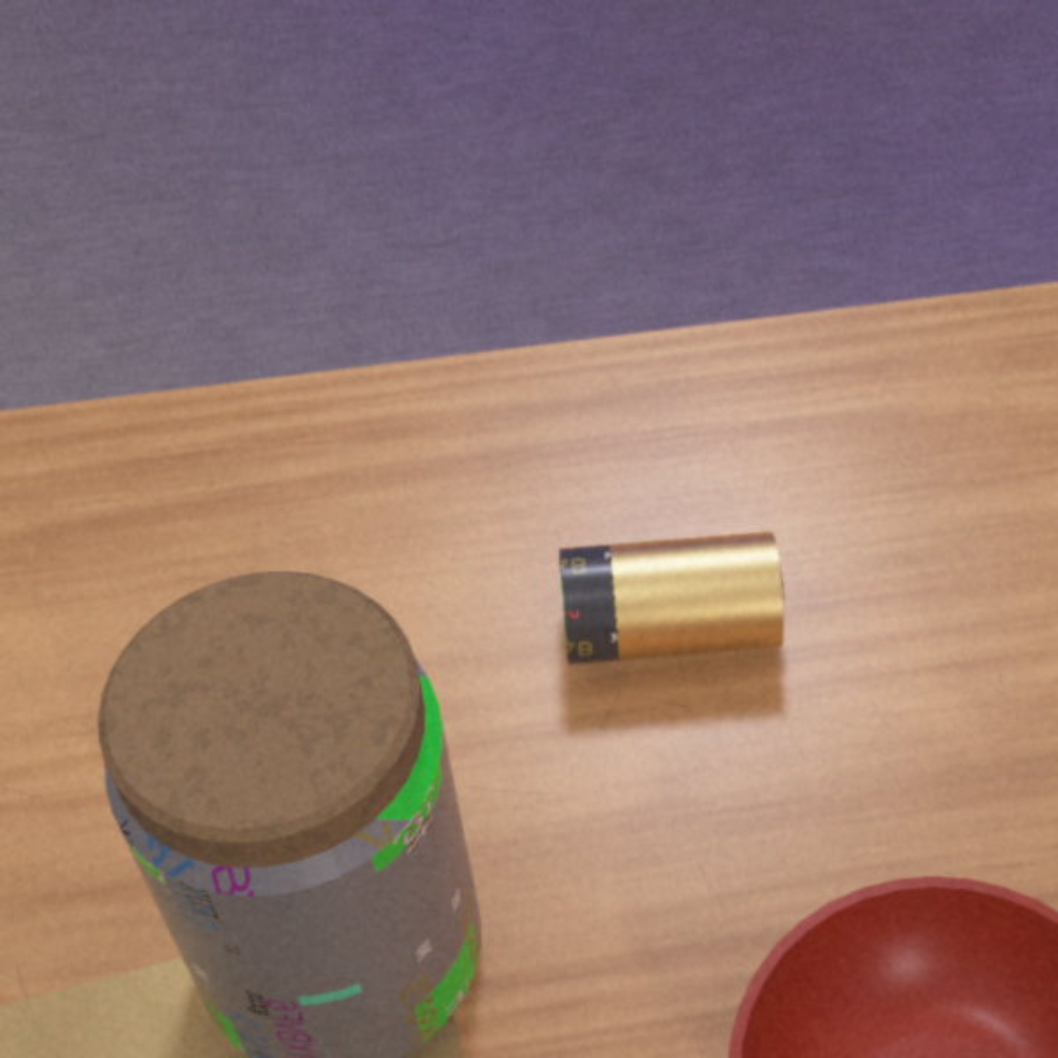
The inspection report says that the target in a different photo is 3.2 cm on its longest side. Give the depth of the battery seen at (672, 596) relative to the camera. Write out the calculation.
Physical size ≈ 6.1 cm
Endpoints: (562, 606), (782, 588)
Size in the image = sqrt((782 - 562)^2 + (606 - 588)^2) = 221 px
Focal length ≈ 1990 px
Distance = focal length * physical size / size in the image = 1990 * 6.1 / 221 = 54.9 cm
